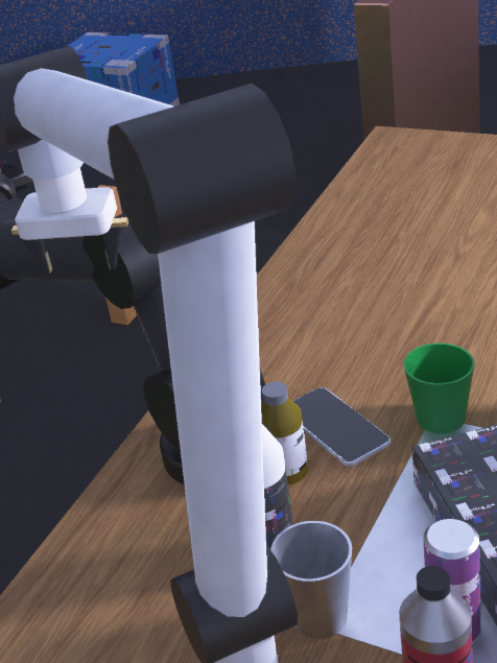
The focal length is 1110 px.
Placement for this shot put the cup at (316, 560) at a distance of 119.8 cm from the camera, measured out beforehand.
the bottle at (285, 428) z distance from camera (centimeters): 132.6
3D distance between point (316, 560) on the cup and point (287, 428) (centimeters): 18.4
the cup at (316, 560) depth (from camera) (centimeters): 119.8
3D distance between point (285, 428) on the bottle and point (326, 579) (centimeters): 25.2
